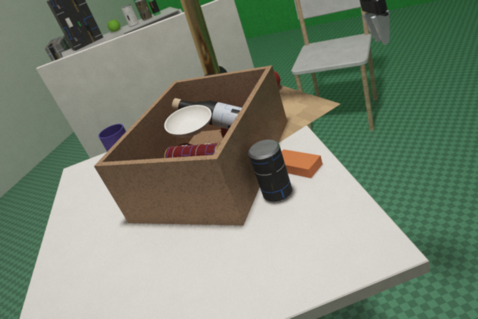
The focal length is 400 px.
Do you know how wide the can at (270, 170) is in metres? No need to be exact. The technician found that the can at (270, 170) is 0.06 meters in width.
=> It's 0.06 meters, as stated.
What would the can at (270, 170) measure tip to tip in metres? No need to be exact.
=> It's 0.13 meters long.
